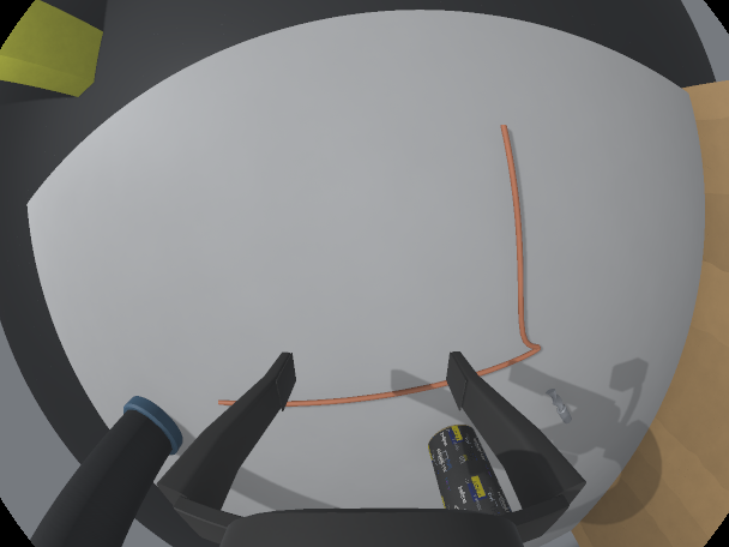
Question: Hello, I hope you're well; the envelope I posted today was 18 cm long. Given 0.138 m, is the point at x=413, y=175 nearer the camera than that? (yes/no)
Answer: No.

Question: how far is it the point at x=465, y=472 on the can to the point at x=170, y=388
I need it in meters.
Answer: 0.303

